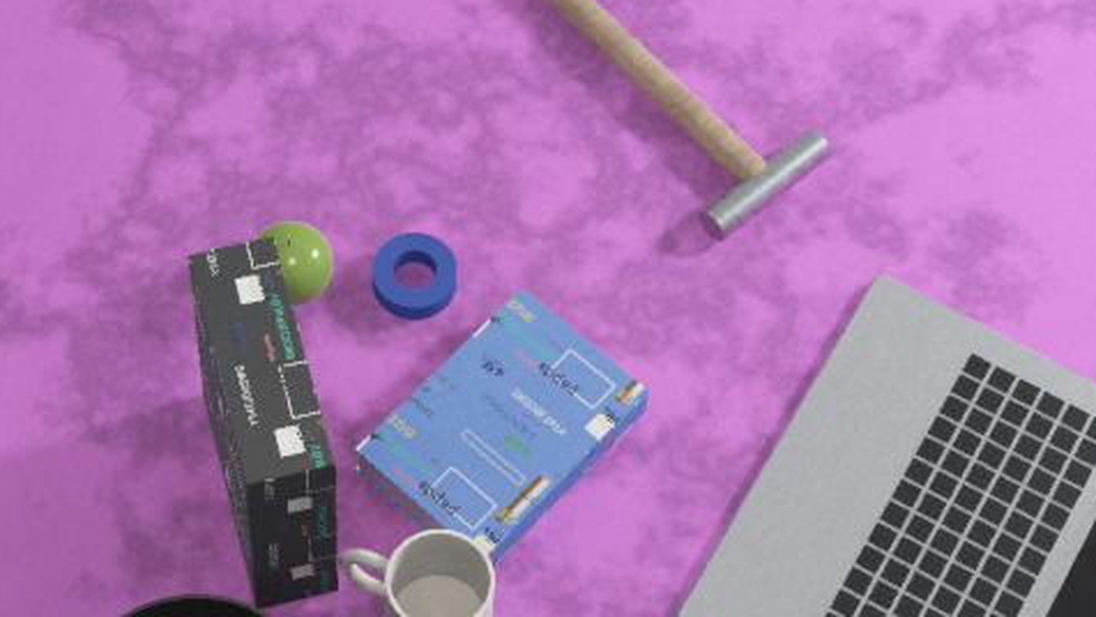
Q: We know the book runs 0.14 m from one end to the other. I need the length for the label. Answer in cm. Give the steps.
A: Actual size ≈ 14.0 cm (given)
Answer: 14.0 cm
